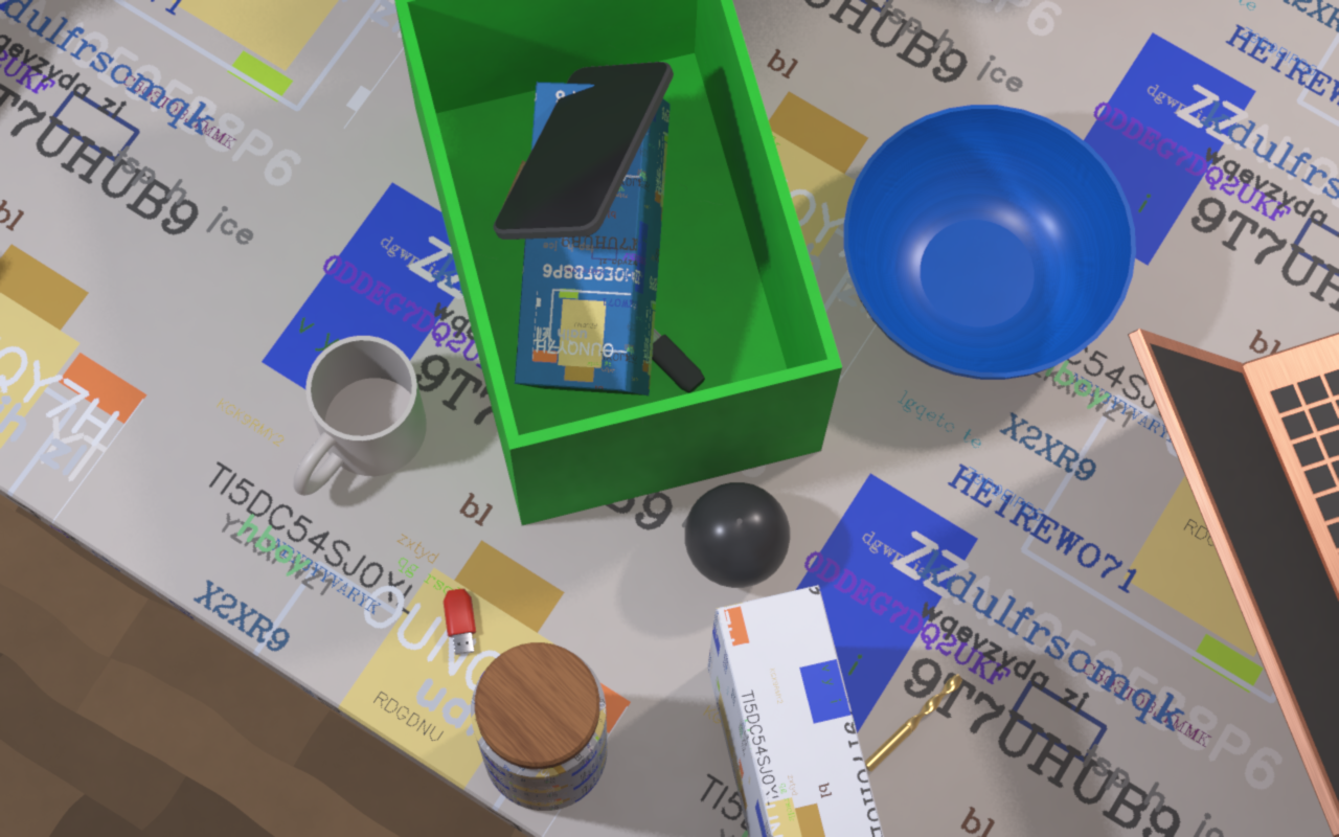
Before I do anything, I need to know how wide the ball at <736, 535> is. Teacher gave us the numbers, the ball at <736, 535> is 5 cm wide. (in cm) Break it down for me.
True span: about 5.0 cm (given)
Answer: 5.0 cm
